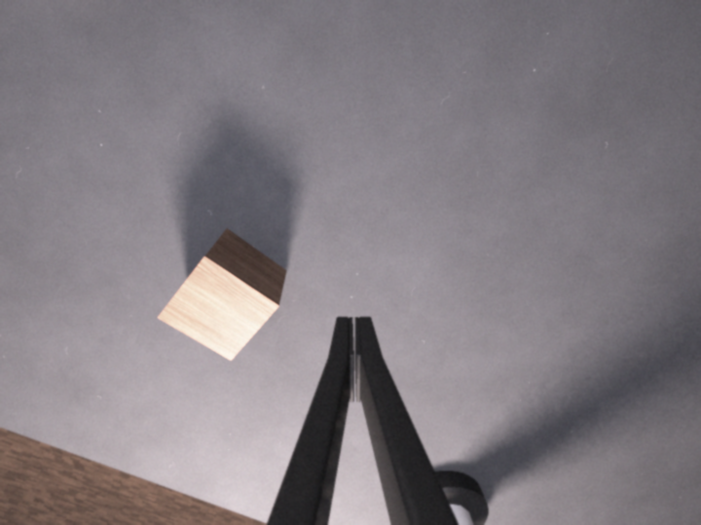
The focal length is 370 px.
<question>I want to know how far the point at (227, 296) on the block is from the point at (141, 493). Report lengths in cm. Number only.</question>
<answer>189.6</answer>
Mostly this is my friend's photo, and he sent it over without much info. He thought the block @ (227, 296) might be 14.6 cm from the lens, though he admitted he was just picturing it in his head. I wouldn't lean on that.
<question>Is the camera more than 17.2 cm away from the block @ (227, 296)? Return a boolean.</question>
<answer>True</answer>
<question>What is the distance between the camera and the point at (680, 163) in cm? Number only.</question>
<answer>24.5</answer>
